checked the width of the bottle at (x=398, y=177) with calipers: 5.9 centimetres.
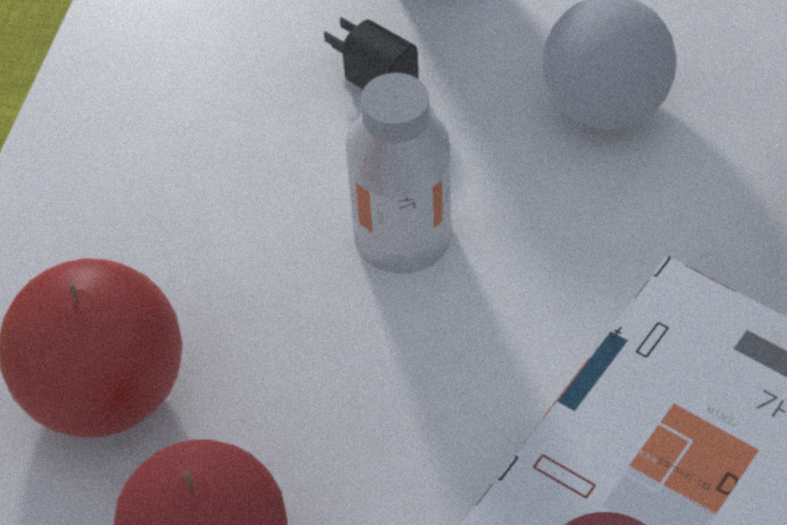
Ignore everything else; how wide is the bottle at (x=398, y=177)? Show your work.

Real size ≈ 5.9 cm (from the question)
No estimate is needed, so the answer is 5.9 cm.
